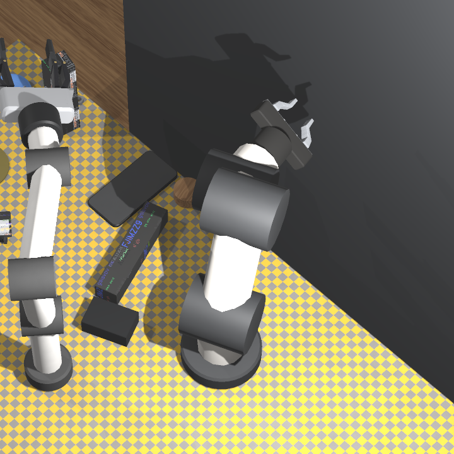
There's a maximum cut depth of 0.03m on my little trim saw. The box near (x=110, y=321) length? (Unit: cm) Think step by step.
Distance ~ 328.0 cm
Endpoints: (86, 312), (134, 330)
Span in pixels = sqrt((134 - 86)**2 + (330 - 312)**2) = 51 px
Focal length ~ 1940 px
Actual span = distance * span in pixels / focal length = 328.0 * 51 / 1940 = 8.6 cm
